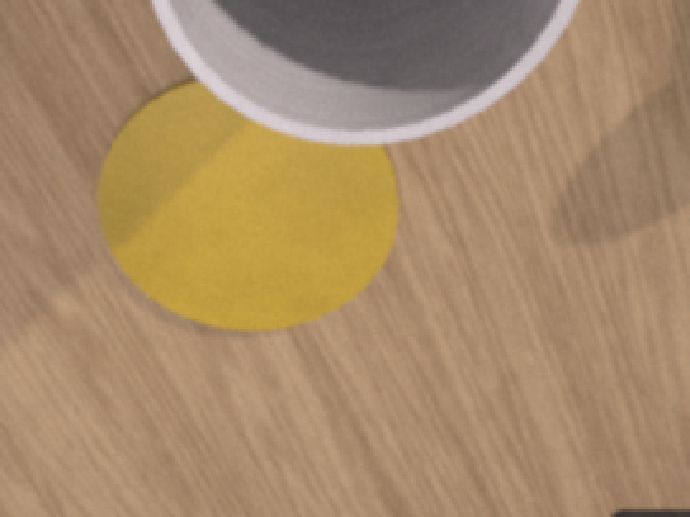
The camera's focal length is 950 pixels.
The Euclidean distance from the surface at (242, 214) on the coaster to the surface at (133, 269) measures 45 millimetres.
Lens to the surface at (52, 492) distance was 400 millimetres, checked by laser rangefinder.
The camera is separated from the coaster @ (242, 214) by 318 millimetres.
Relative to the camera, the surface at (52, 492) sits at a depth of 400 millimetres.
